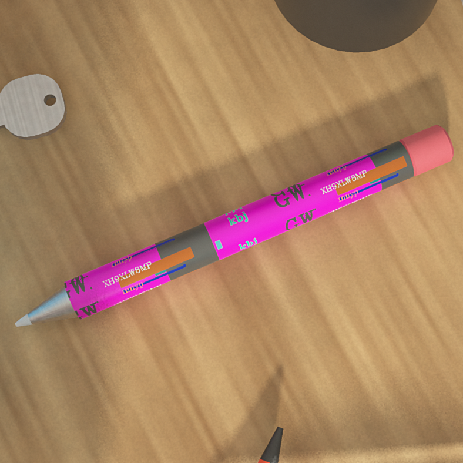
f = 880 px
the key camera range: 28.5 cm.
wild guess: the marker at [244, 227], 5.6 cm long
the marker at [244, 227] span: 14.6 cm.
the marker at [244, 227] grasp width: 1.2 cm.
